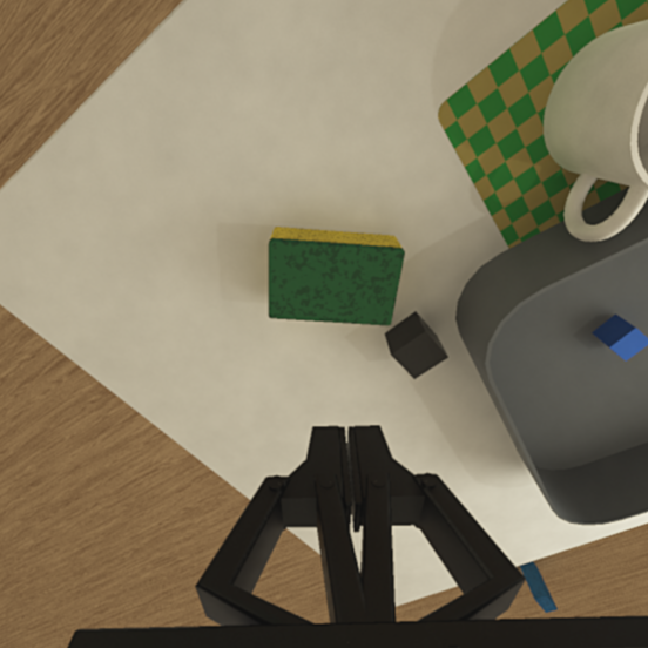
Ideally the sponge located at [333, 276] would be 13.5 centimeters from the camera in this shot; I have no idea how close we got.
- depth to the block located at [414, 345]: 29.7 centimeters
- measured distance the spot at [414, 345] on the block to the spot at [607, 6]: 23.9 centimeters
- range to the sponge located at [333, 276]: 26.5 centimeters
